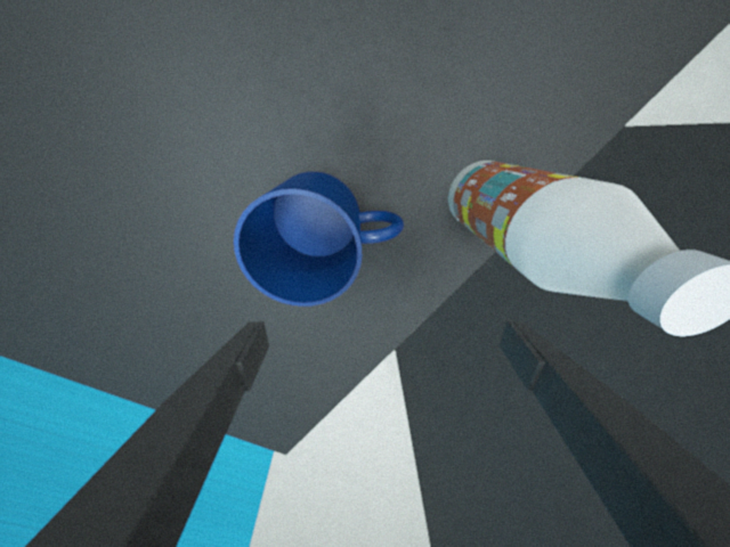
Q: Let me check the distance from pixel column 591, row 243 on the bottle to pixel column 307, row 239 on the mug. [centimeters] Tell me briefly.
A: Somewhere around 23 centimetres.
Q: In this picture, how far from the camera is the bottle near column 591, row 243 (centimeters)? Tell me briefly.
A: Estimated at 12.1 centimetres.
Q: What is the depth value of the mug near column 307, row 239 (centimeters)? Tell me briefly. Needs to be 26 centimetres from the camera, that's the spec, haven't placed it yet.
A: The depth is 28 centimetres.
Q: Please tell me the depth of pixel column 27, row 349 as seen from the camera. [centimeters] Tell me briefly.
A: I'd say 34.2 centimetres.
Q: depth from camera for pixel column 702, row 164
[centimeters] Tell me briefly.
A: It's roughly 48.2 centimetres from the lens.
